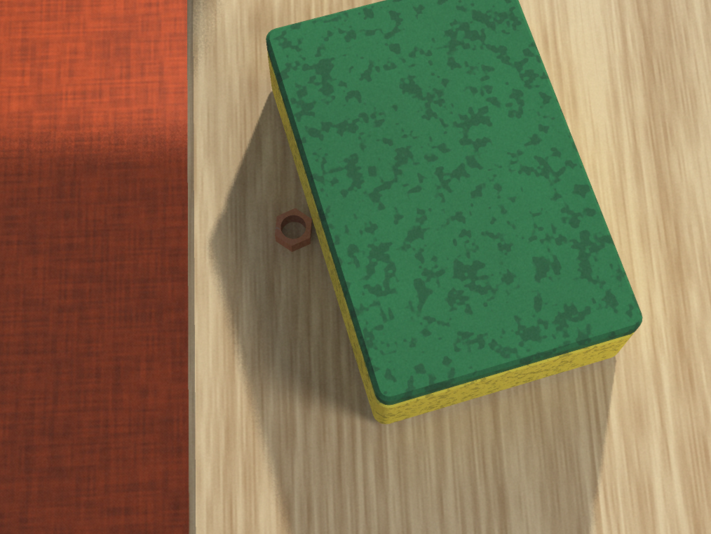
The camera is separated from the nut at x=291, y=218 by 13.3 in.
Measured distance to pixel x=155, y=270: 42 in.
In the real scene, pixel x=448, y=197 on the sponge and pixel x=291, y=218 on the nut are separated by 1.9 in, point to point.
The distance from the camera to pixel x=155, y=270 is 42 in.
